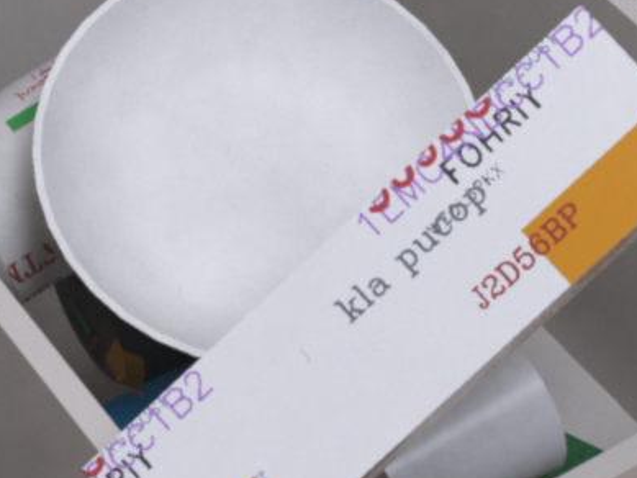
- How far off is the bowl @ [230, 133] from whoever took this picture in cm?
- 98.7 cm.
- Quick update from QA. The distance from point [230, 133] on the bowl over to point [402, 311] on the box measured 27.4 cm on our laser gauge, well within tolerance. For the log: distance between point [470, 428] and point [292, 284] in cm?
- 28 cm.
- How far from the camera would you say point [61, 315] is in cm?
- 115.8 cm.
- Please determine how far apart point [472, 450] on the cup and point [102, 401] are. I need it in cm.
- 20.5 cm.
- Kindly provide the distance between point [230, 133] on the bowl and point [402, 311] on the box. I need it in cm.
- 27.4 cm.
